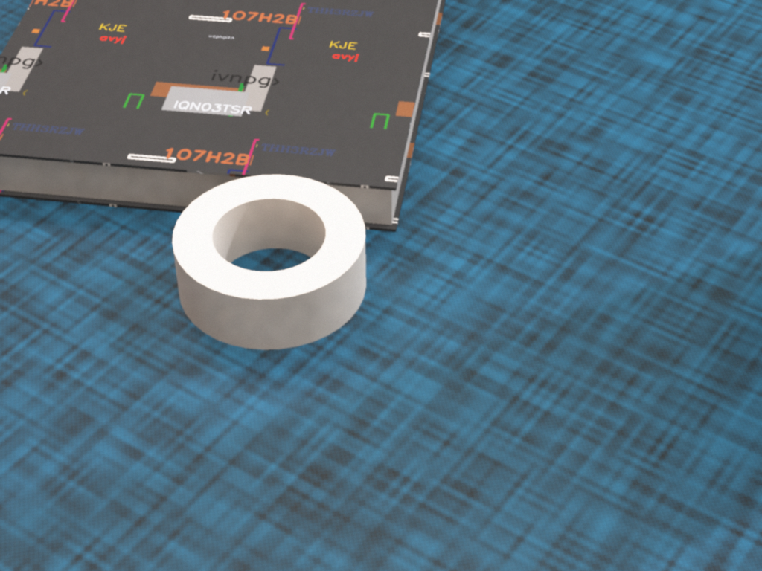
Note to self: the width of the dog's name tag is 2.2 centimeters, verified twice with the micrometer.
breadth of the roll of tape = 5.2 centimeters
